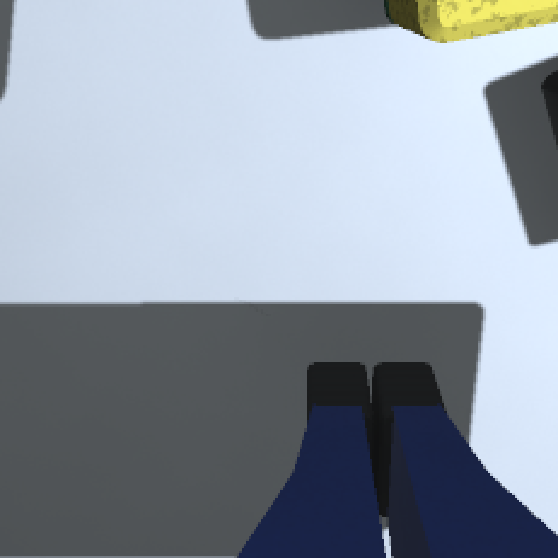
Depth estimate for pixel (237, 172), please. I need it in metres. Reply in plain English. The camera is 0.124 m from pixel (237, 172).
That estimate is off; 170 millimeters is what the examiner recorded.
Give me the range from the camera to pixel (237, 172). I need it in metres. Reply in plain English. Depth: 0.17 m.
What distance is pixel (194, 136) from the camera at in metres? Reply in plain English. Depth: 0.166 m.
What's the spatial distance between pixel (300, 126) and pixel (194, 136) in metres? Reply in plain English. Straight line: 0.028 m.
